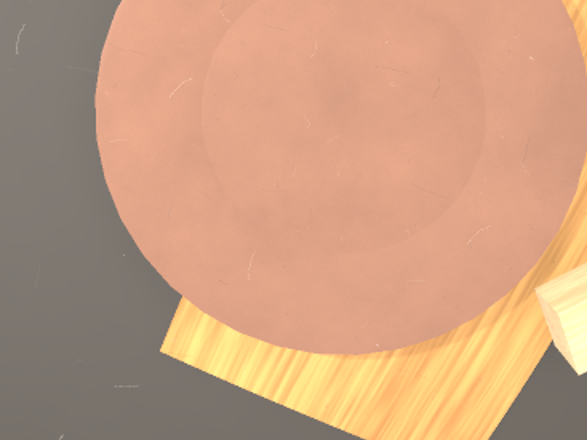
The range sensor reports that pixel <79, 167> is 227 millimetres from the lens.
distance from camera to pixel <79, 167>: 227 millimetres
